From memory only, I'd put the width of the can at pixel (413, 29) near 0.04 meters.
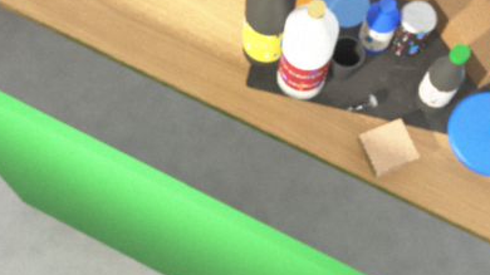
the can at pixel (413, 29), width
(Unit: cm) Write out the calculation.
Distance: about 165.8 cm
Endpoints: (398, 22), (427, 36)
Apparent size = sqrt((427 - 398)^2 + (36 - 22)^2) = 32 px
Focal length: about 910 px
Actual size = distance * apparent size / focal length = 165.8 * 32 / 910 = 5.8 cm
